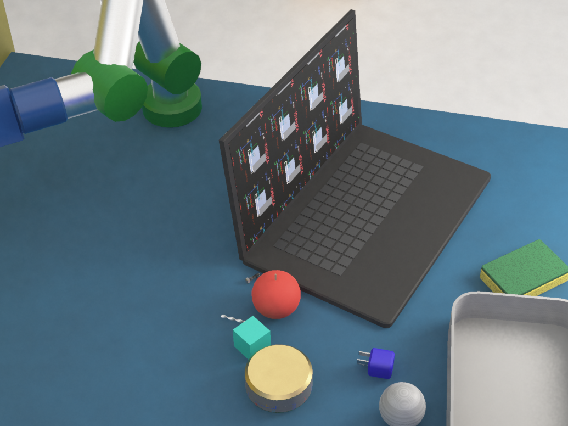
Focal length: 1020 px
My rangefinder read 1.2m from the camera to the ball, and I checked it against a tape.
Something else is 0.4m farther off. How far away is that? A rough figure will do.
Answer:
That comes to 1.6m.
